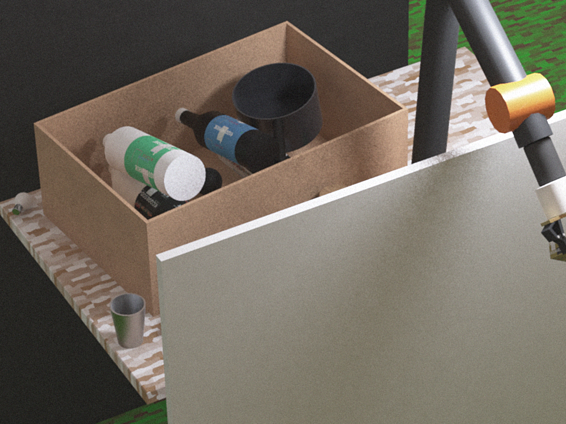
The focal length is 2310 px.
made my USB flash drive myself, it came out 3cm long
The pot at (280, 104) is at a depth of 467cm.
